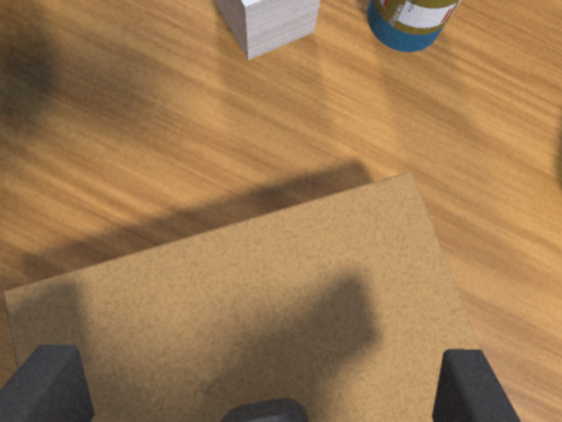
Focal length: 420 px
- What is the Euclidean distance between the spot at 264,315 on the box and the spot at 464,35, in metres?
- It's about 0.19 meters.
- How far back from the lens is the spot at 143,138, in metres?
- 0.2 meters, roughly.
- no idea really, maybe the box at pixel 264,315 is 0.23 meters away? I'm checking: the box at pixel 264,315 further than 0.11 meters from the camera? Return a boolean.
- true
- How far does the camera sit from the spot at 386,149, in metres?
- Depth: 0.21 meters.
